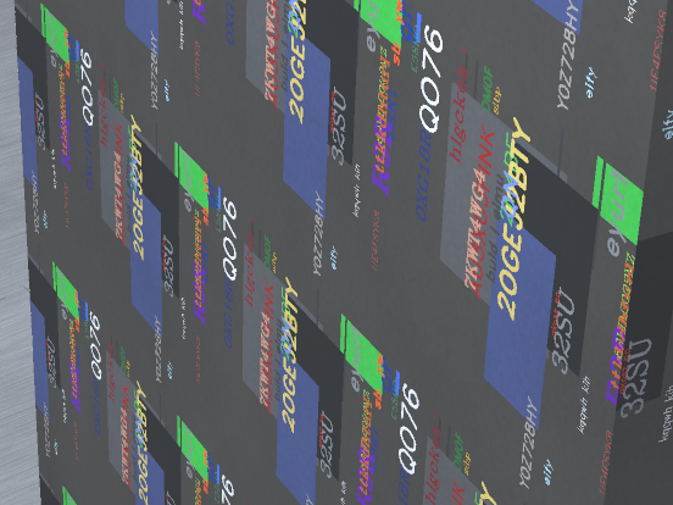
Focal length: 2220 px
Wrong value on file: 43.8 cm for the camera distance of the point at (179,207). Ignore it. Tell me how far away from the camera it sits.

36.4 cm

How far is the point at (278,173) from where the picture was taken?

32.6 cm

